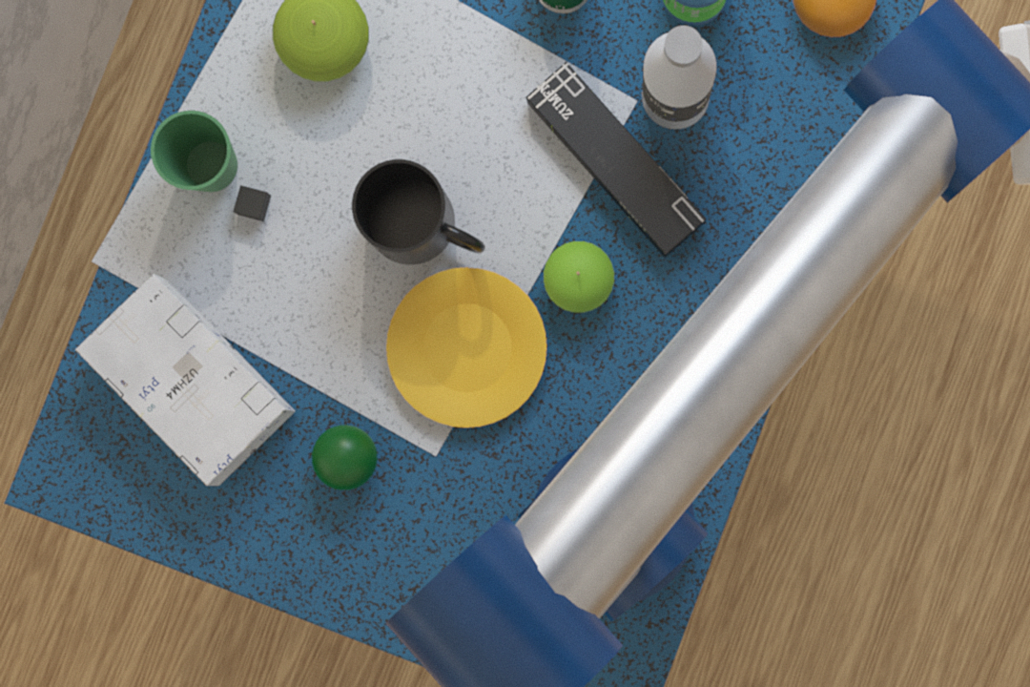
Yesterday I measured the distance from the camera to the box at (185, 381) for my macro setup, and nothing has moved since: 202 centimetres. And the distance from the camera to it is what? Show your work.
Distance from the camera = 202.0 cm (from the question)
No estimate is needed, so the answer is 202.0 cm.
